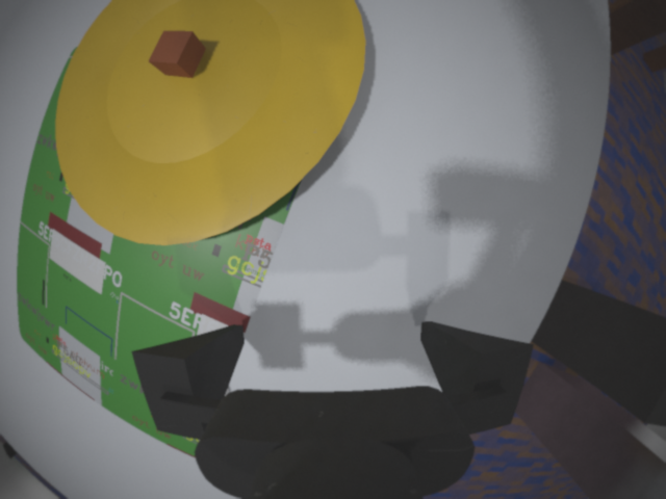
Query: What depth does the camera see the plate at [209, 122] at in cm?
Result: 14.9
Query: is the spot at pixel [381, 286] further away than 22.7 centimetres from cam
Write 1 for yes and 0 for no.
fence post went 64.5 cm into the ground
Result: 0
